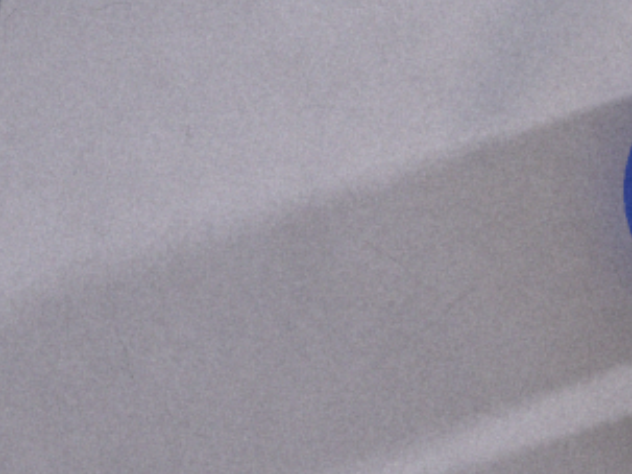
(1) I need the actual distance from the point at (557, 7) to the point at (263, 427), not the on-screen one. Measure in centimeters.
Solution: 13.9 cm
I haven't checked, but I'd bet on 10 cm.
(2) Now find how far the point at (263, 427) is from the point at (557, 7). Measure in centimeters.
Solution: 13.9 cm
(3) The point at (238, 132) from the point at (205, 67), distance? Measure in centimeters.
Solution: 1.9 cm
